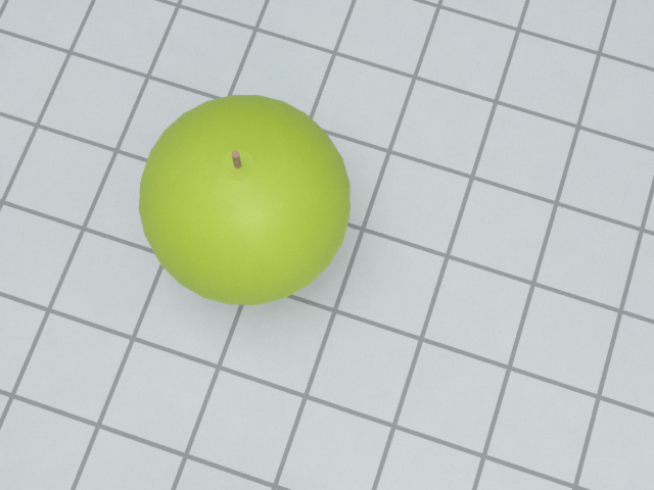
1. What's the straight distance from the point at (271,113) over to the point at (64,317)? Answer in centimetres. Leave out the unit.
11.9
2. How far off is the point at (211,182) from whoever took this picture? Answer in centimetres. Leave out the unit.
34
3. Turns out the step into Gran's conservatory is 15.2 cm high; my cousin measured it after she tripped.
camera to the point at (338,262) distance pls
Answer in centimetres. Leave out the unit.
40.4
